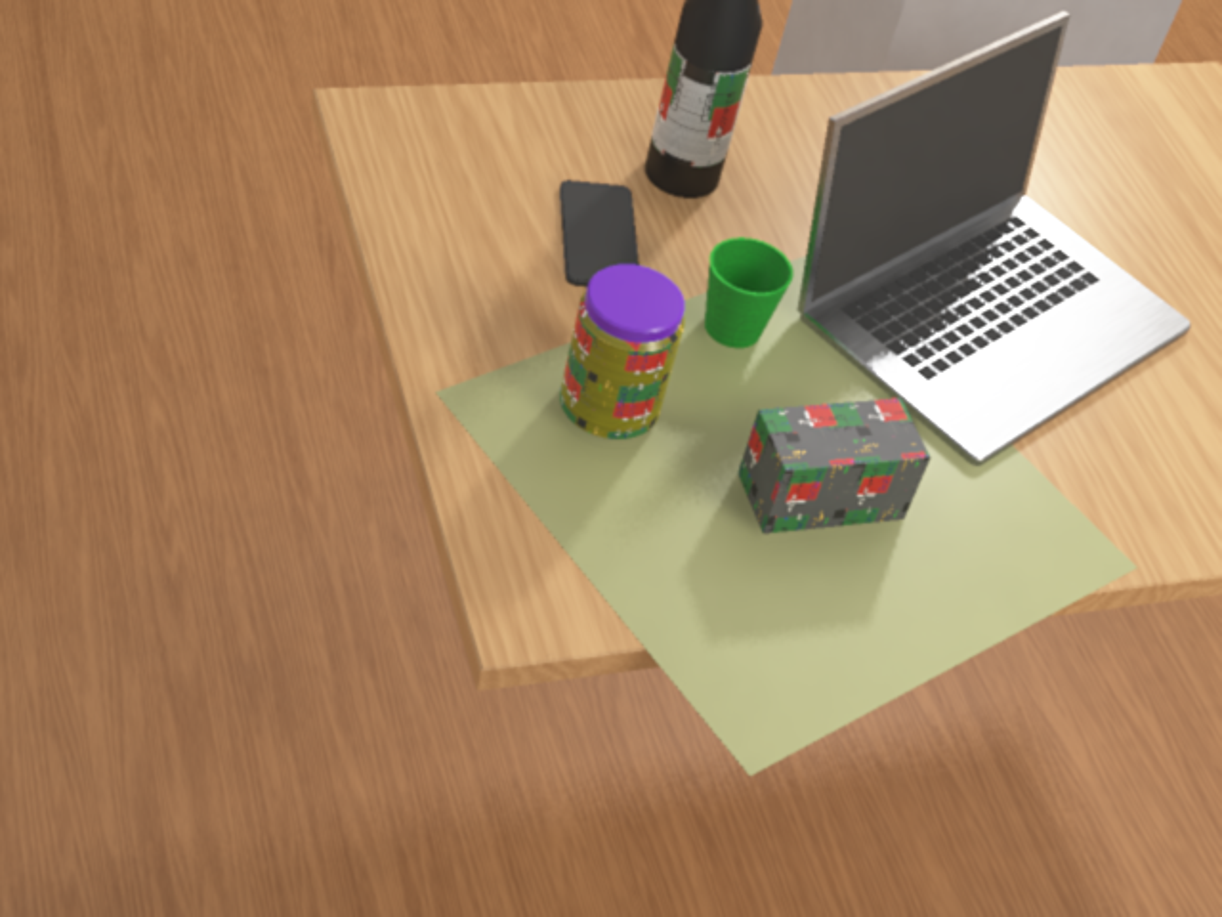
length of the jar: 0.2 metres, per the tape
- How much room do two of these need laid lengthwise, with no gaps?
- It works out to 0.4 metres.
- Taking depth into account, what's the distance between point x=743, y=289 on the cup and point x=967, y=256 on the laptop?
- 0.34 metres
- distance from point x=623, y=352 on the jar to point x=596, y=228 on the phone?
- I get 0.39 metres.
